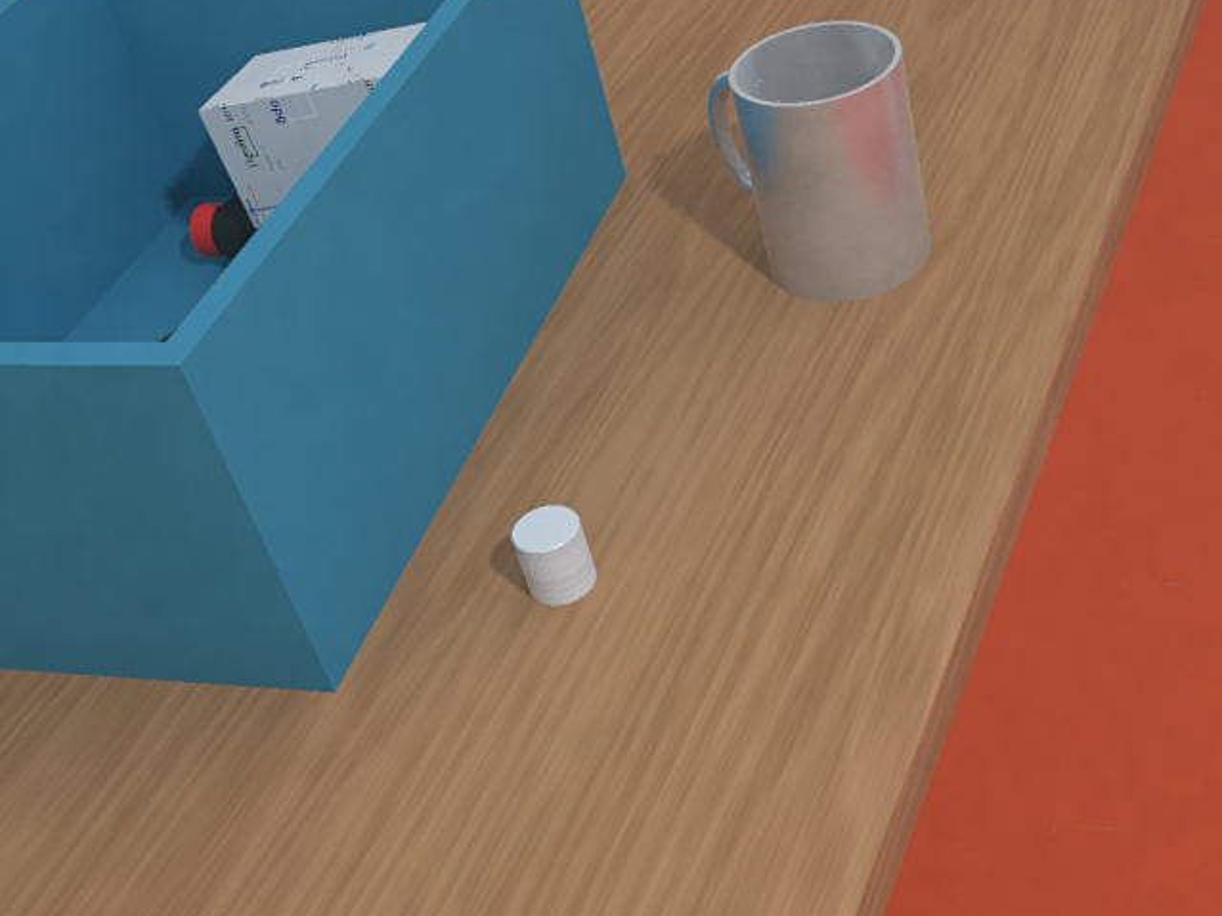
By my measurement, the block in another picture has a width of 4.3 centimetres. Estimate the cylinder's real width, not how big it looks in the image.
2.7 centimetres
